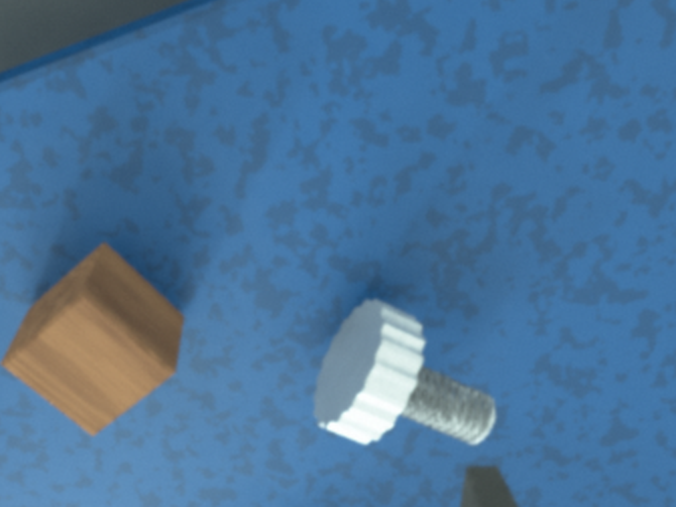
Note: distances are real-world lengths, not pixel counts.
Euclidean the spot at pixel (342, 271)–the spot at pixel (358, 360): 1.1 inches
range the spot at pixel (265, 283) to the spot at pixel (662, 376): 5.2 inches
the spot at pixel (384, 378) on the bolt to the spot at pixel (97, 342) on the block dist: 2.9 inches
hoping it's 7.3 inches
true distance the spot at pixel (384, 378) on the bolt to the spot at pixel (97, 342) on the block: 2.9 inches
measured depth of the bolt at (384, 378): 7.5 inches
